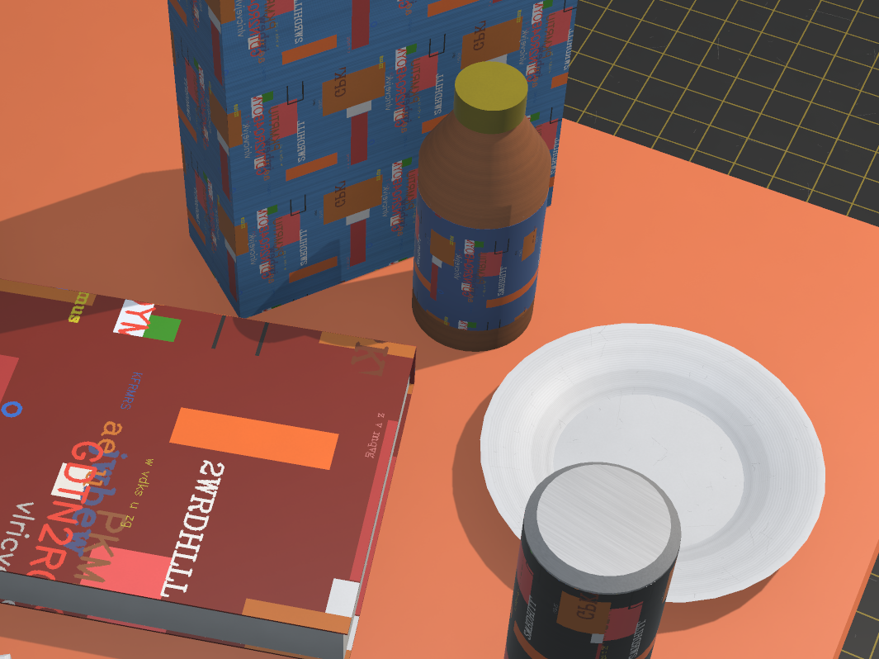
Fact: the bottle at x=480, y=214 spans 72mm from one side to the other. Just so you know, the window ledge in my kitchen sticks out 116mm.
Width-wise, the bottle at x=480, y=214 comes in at 72mm.
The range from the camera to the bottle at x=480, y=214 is 965mm.
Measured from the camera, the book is 958mm away.
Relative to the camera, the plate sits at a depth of 1010mm.
